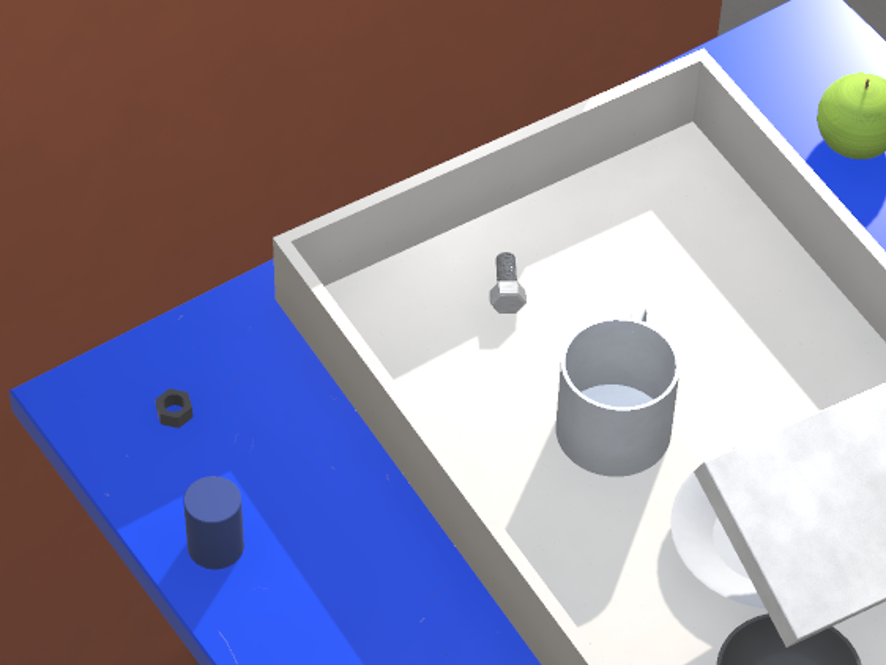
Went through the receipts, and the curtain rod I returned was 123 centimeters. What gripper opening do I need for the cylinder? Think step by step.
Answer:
Depth ≈ 222.8 cm
Edge pixels: (187, 524), (242, 520)
Size in the image = √((242 - 187)² + (524 - 520)²) = 55 px
Focal length ≈ 3050 px
Actual size = depth × size in the image / focal length = 222.8 × 55 / 3050 = 4.0 cm
